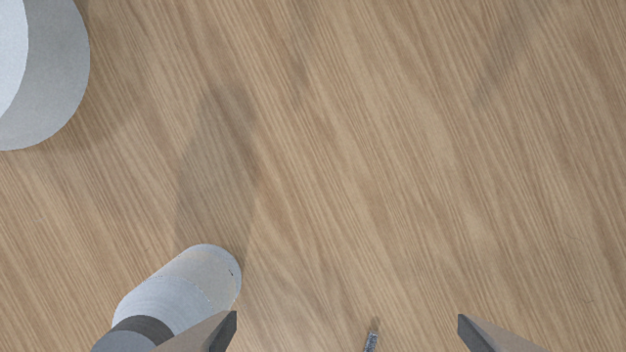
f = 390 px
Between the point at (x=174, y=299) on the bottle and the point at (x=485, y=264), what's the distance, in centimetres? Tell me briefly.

Around 17.6cm.

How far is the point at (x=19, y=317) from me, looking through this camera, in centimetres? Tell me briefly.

Looks like 24.9cm.

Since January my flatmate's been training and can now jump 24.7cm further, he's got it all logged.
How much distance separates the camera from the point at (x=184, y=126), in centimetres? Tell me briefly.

It's roughly 23.3cm from the lens.

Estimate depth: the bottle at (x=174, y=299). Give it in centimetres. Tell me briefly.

Its depth is about 16.8cm.

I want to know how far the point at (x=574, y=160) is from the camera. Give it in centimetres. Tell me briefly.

That's 22.6cm.

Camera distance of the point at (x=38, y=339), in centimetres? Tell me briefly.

It's 25cm away.

